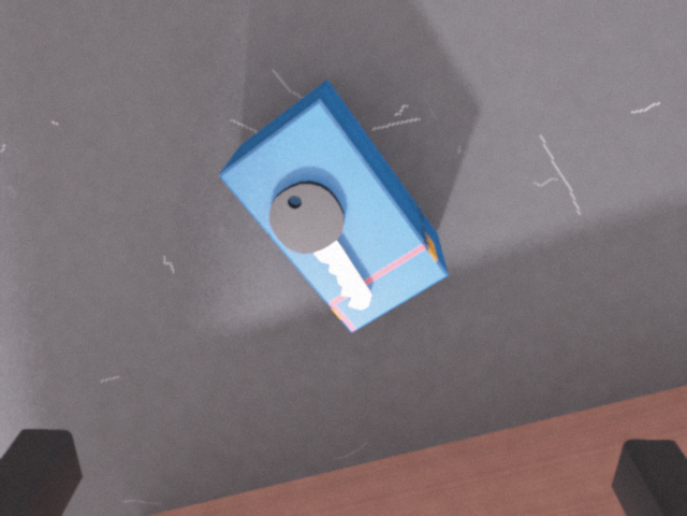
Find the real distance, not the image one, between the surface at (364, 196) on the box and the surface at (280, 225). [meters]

Roughly 0.025 m.

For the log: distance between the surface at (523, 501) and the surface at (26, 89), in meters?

0.222 m or so.

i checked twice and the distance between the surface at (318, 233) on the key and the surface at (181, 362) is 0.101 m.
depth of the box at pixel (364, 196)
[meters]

The depth is 0.166 m.

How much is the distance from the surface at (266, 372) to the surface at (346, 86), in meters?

It comes to 0.117 m.

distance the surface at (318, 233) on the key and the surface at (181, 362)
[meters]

0.101 m

